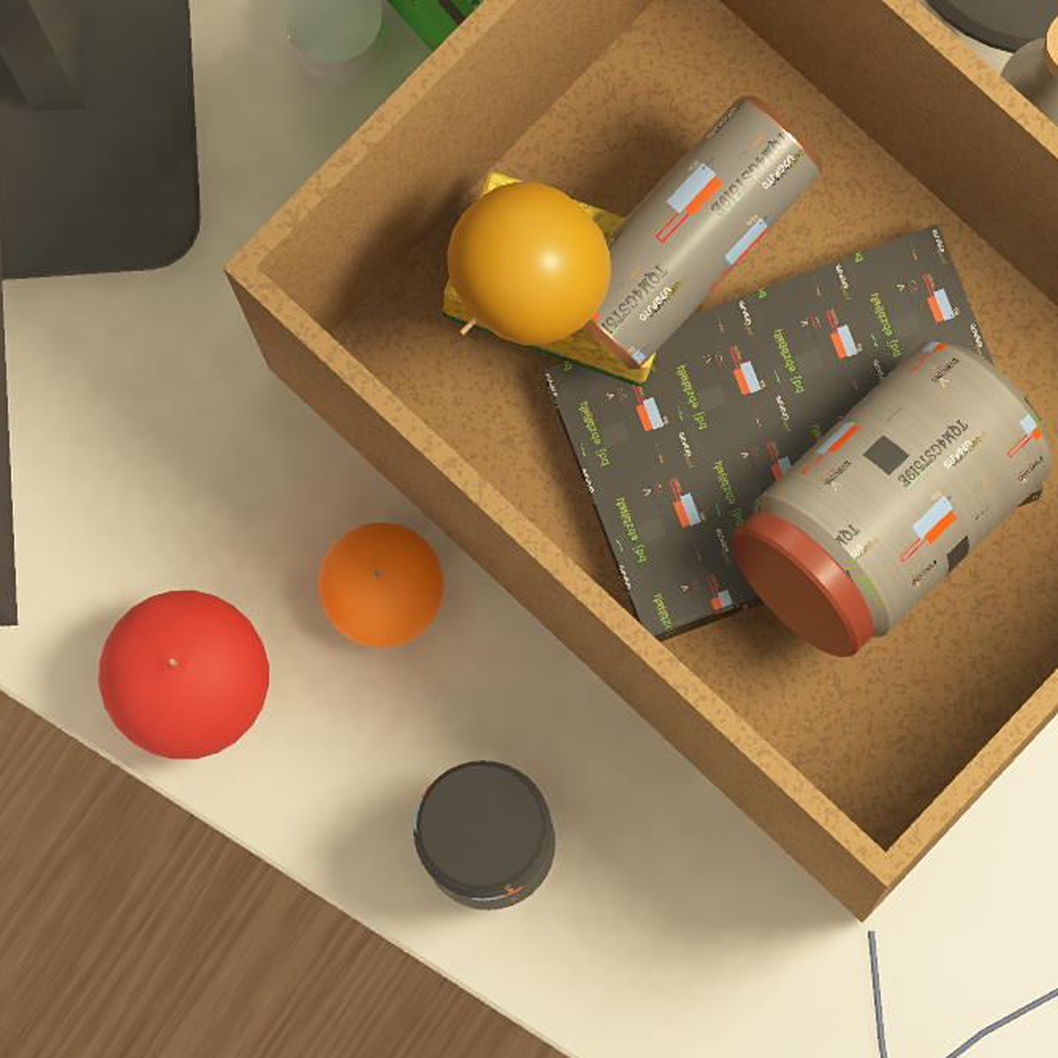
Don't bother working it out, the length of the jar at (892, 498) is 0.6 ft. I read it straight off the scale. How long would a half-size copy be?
That would be 0.3 ft.
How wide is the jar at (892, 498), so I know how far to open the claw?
0.3 ft wide.
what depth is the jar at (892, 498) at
The camera is 7.4 ft from the jar at (892, 498).
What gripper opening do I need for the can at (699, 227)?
0.2 ft
